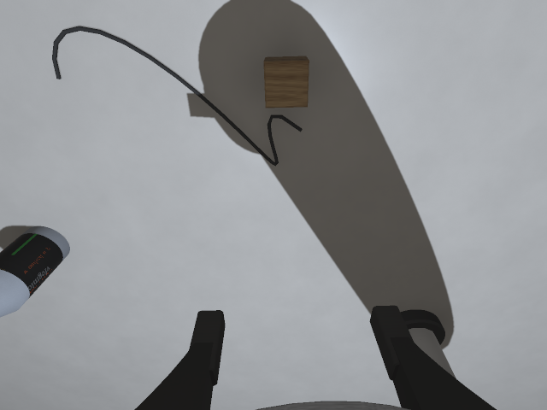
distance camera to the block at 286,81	25 cm
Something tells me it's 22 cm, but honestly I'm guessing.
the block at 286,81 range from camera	25 cm
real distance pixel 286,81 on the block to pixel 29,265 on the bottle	34 cm
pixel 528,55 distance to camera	26 cm
